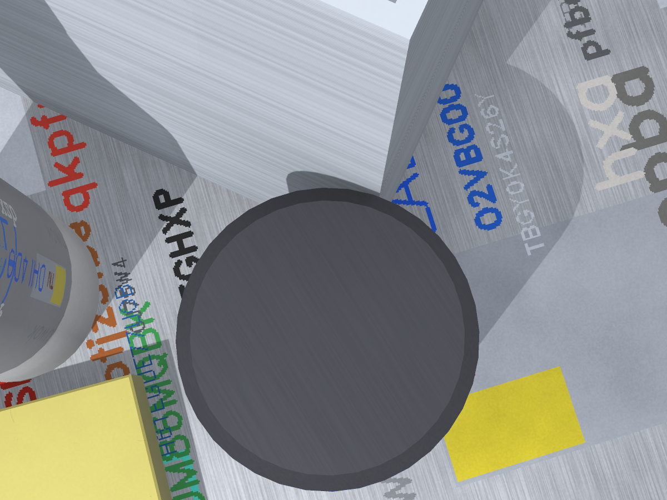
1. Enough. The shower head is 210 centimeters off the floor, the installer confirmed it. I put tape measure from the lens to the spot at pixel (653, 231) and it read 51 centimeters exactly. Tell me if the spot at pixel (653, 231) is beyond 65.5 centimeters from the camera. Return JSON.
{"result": false}
